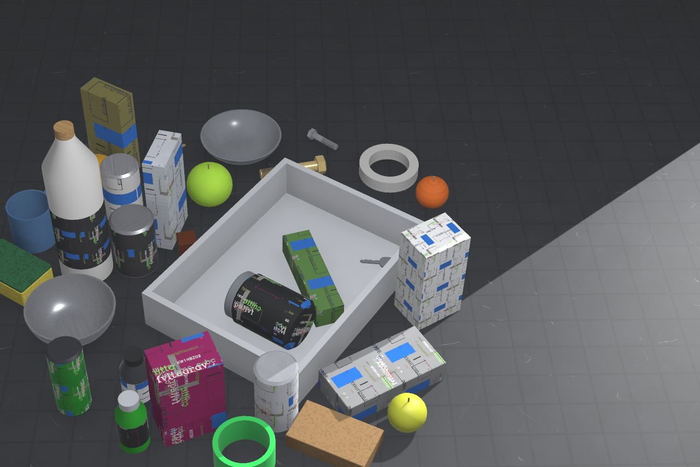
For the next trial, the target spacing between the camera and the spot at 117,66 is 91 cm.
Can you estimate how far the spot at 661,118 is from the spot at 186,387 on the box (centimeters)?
118
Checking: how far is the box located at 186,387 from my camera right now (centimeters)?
173
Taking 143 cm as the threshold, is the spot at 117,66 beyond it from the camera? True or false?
True
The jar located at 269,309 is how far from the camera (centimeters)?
190
